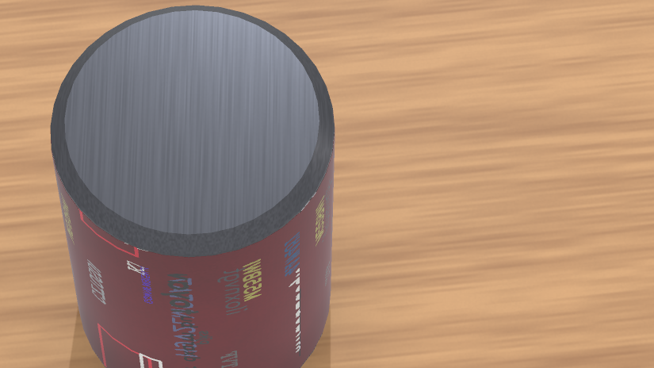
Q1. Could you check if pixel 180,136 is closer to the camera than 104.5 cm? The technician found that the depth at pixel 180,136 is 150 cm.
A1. Nope.

